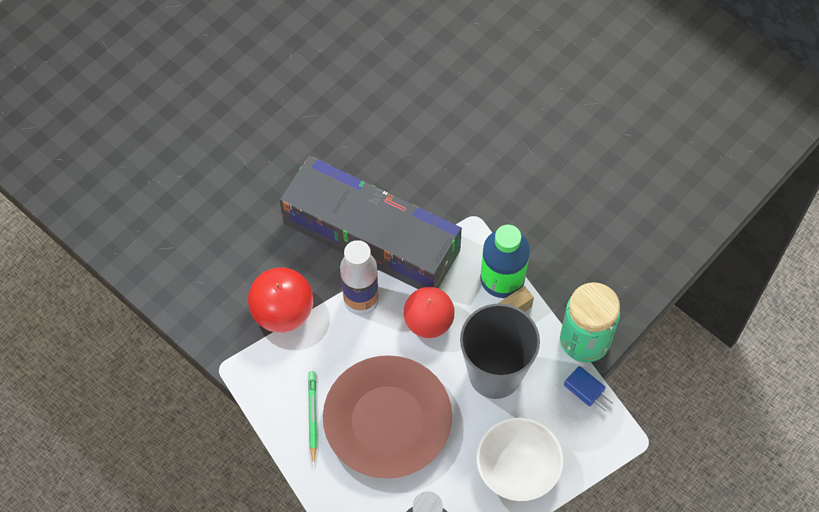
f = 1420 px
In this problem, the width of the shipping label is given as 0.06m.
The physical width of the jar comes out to 0.06m.
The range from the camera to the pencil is 1.67m.
